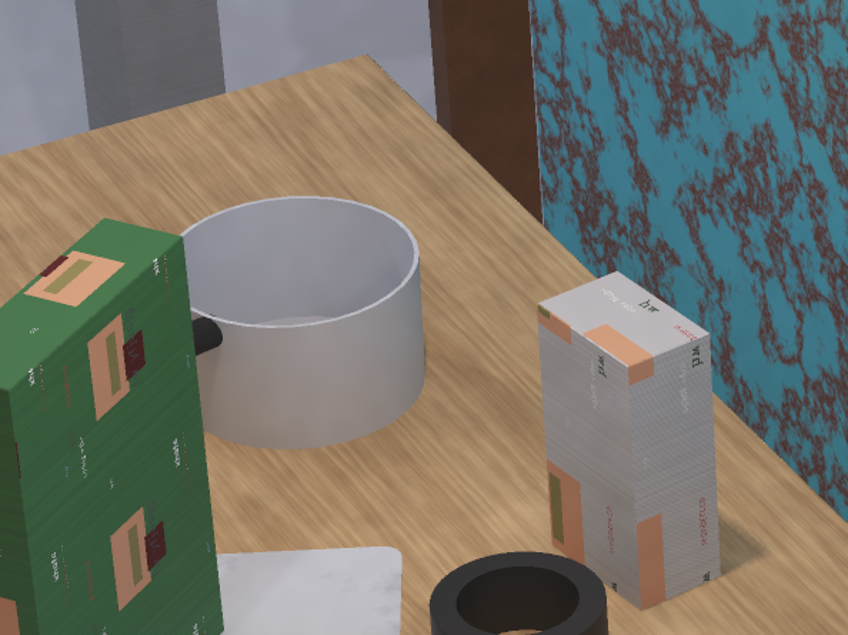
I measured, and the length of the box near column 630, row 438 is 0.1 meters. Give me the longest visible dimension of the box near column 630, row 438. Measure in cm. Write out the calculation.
Real size = 10.0 cm, as given
No estimate is needed, so the answer is 10.0 cm.
